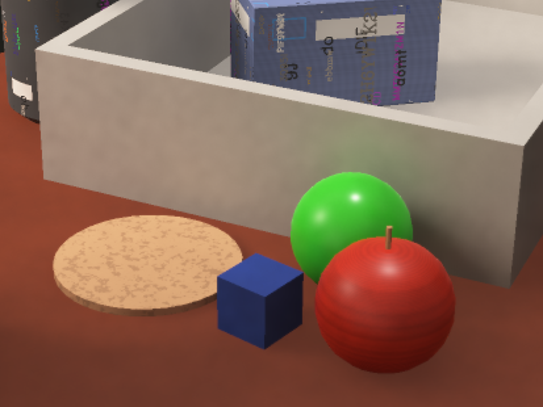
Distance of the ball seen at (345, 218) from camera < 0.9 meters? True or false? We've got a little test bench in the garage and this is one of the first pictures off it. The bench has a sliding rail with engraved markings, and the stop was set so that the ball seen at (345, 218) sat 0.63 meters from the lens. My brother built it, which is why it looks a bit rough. true
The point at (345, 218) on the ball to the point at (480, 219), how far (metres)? approximately 0.07 meters
